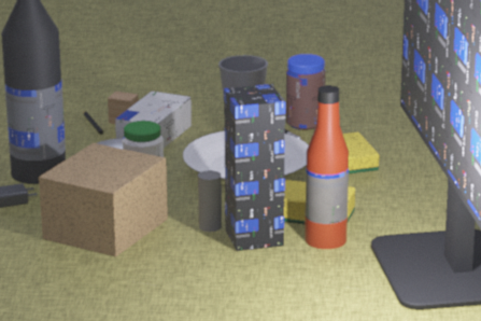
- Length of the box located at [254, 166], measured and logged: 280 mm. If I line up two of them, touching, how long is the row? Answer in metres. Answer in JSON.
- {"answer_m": 0.56}
